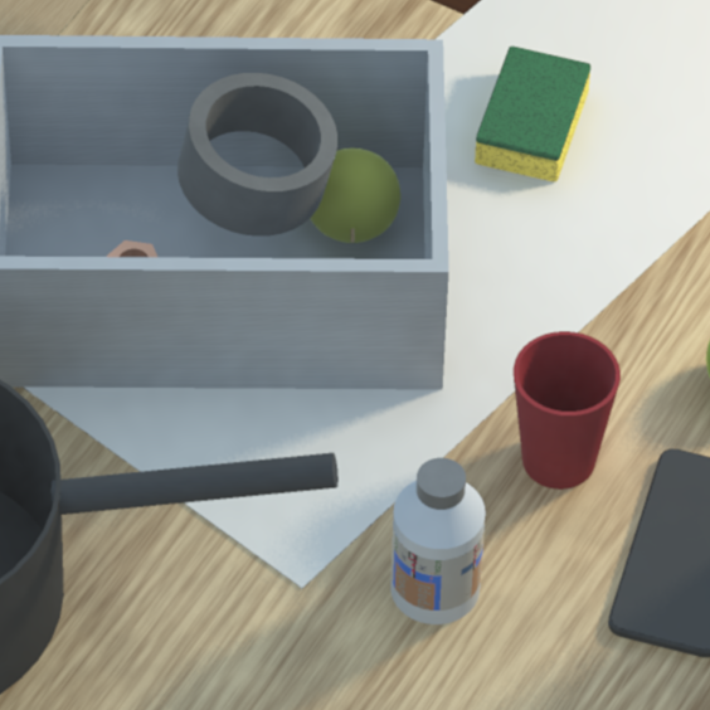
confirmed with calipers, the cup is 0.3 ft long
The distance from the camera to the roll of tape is 7.8 ft.
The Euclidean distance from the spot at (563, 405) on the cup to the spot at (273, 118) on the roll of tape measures 0.8 ft.
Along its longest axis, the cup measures 0.3 ft.
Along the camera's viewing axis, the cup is 7.6 ft out.
